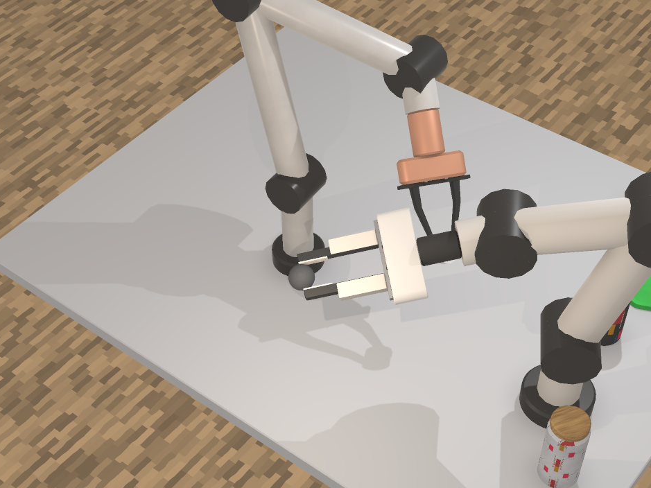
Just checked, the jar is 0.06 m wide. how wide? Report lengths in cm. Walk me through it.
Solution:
Real span = 6.0 cm (your figure)
Answer: 6.0 cm
